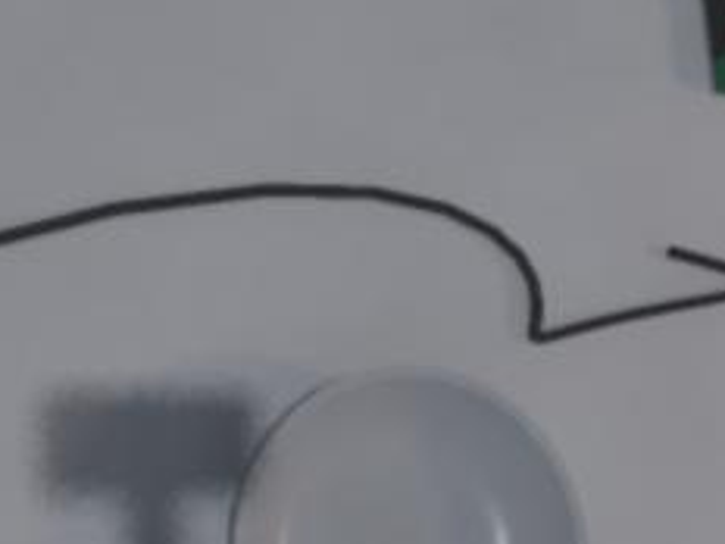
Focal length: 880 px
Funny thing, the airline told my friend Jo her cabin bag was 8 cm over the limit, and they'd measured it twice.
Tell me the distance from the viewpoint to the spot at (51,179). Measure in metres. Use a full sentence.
The camera sees the spot at (51,179) at a depth of 0.218 m.
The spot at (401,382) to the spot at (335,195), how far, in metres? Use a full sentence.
From the spot at (401,382) to the spot at (335,195) it is 0.055 m.
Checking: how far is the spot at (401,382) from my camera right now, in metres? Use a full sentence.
Measured from the camera, the spot at (401,382) is 0.224 m away.
